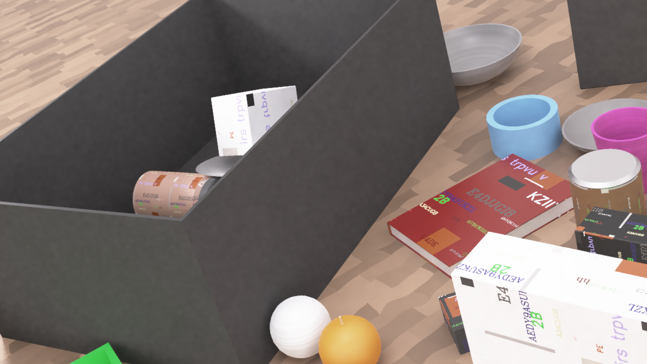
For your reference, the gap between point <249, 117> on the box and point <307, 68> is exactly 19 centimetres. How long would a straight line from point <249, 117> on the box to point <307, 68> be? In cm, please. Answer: 19 centimetres.
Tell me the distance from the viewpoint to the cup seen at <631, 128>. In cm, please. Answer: Approximately 92.4 centimetres.
